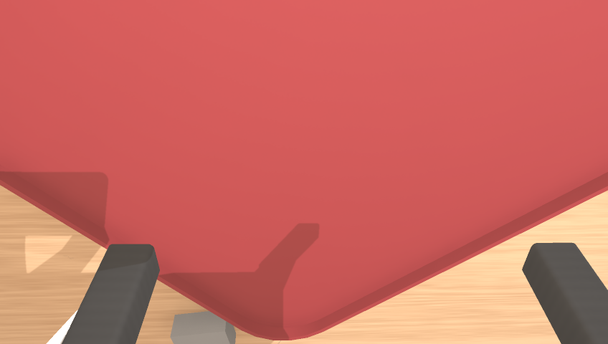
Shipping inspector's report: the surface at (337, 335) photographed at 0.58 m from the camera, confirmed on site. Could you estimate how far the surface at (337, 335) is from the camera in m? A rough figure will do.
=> 0.58 m
